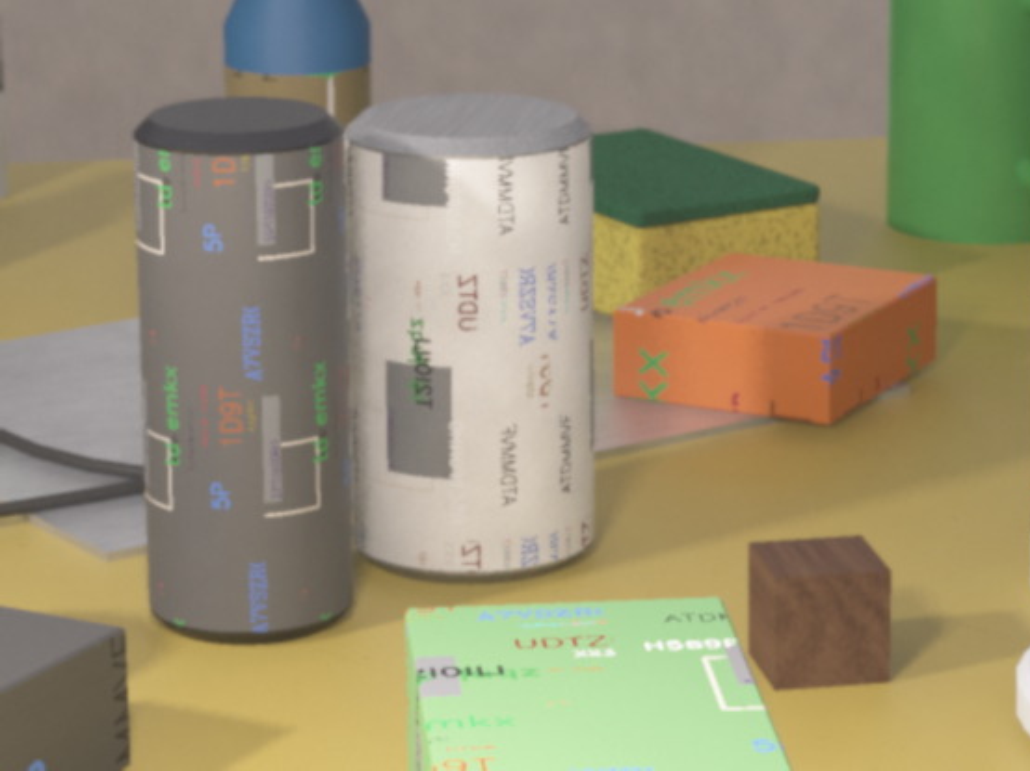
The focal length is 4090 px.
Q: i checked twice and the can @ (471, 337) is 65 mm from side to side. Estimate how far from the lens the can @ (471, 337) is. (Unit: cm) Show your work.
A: True size ≈ 6.5 cm, as given
Endpoints: (347, 339), (591, 338)
Size in pixels = √((591 - 347)² + (339 - 338)²) = 244 px
Distance = focal length · true size / size in pixels = 4090 · 6.5 / 244 = 109.0 cm
